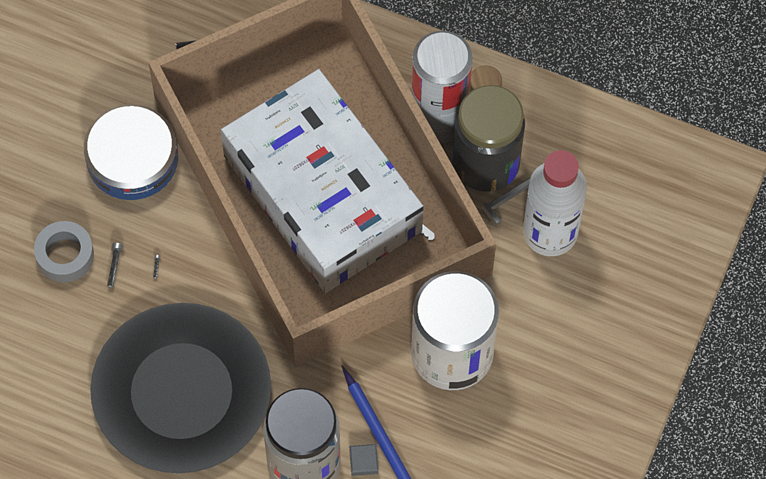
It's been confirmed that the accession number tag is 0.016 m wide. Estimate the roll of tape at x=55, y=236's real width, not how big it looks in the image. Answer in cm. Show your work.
Distance from the camera ≈ 236.8 cm
Edges: (36, 258), (92, 244)
Apparent size = √((92 − 36)² + (258 − 244)²) = 58 px
Focal length ≈ 2610 px
Real size = distance from the camera × apparent size ÷ focal length = 236.8 × 58 ÷ 2610 = 5.3 cm
